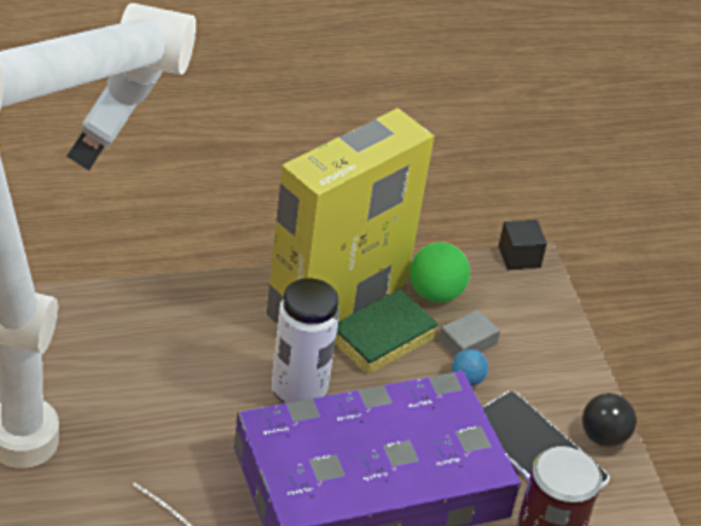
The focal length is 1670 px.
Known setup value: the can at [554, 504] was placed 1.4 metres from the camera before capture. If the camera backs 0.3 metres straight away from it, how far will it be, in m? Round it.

1.7 metres.

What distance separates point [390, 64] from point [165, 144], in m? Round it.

0.5 metres.

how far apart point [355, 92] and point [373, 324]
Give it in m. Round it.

1.4 metres.

